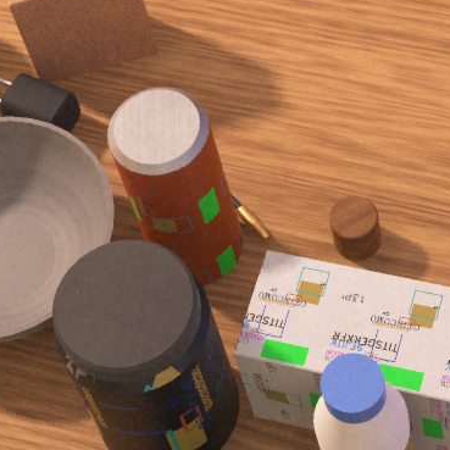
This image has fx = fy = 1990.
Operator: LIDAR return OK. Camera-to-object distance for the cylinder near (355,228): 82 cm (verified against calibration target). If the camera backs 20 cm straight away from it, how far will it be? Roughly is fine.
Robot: 102 cm.
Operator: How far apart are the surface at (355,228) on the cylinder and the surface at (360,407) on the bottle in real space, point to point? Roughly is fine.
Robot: About 14 cm.
